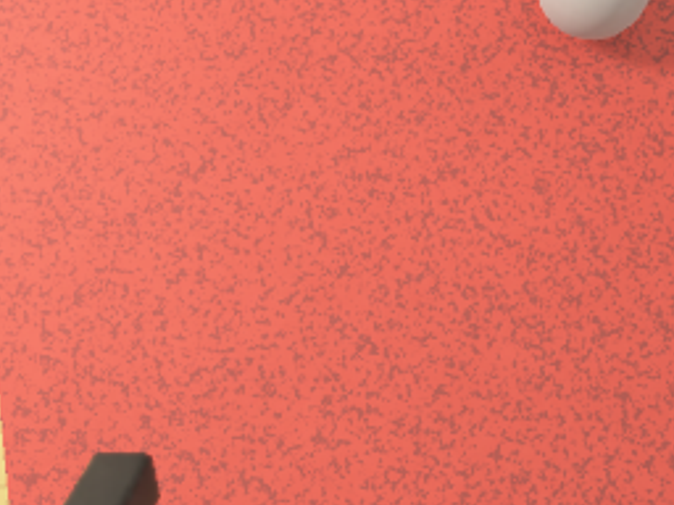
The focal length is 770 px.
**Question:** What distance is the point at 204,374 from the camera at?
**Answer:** 27.1 cm

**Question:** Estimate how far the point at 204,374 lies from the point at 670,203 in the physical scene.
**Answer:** 17.2 cm

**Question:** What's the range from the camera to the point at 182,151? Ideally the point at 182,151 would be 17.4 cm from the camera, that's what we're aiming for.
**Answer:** 28.4 cm

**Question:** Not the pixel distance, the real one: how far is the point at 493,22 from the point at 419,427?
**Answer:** 14.8 cm

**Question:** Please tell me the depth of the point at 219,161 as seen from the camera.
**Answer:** 28.1 cm

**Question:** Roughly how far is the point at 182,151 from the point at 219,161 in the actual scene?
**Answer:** 1.4 cm

